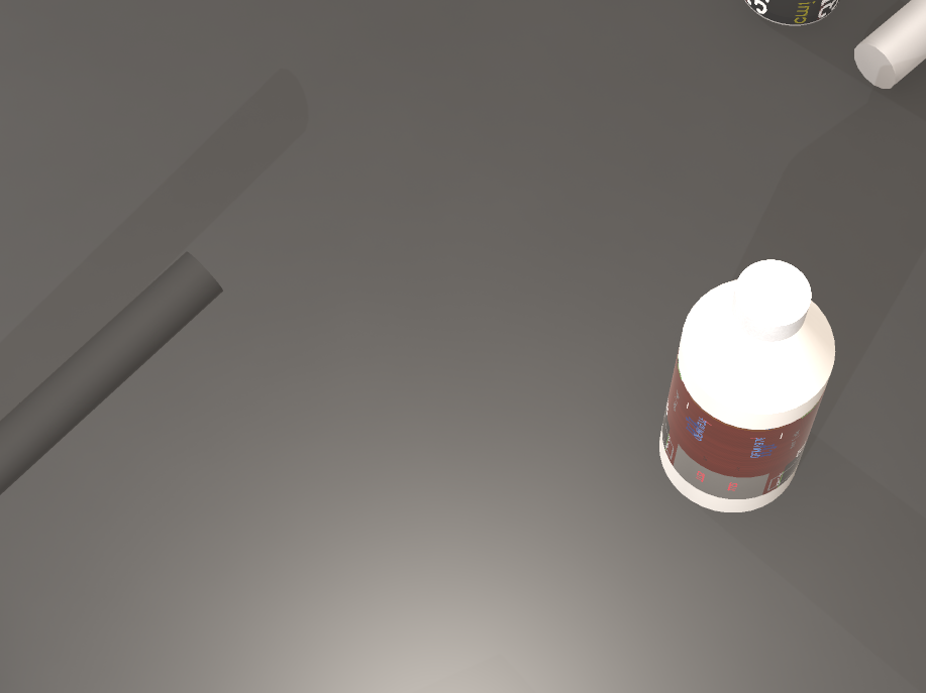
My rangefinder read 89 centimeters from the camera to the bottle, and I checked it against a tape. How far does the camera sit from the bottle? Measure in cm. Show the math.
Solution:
Depth ≈ 89.0 cm (from the question)
No estimate is needed, so the answer is 89.0 cm.
